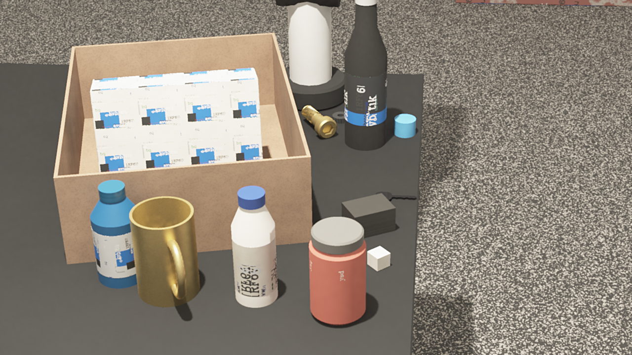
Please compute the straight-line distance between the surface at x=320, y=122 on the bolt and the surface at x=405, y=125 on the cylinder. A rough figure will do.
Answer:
12 cm
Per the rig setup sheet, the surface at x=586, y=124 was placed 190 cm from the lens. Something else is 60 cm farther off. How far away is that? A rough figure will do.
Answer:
250 cm
